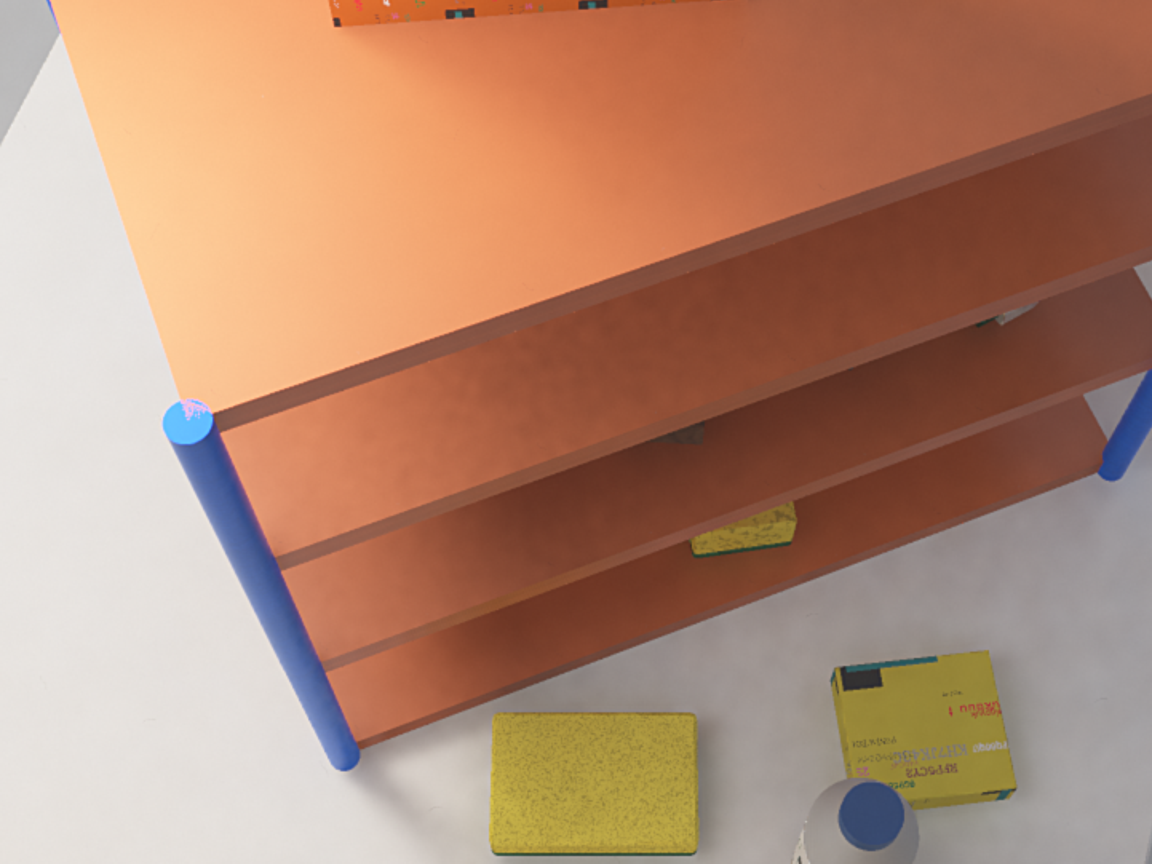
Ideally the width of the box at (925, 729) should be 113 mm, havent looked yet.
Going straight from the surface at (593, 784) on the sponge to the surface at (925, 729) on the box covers 181 mm.
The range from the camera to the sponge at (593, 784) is 1027 mm.
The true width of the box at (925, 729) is 88 mm.
